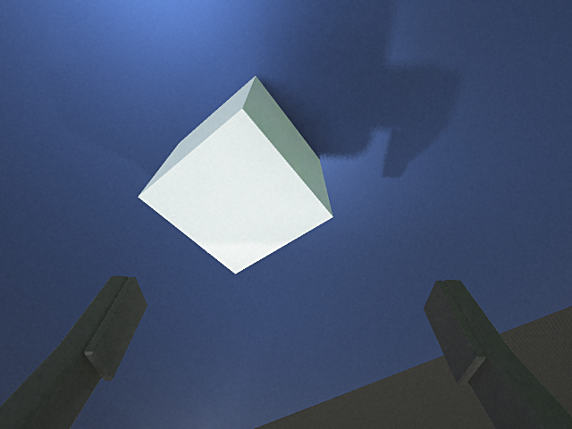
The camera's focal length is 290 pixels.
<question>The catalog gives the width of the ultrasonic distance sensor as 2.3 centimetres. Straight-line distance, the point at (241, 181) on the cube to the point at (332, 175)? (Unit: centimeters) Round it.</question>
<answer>6 centimetres</answer>
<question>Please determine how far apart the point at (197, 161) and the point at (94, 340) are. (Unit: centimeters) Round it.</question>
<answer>5 centimetres</answer>
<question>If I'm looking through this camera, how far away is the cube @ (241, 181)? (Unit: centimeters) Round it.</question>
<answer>9 centimetres</answer>
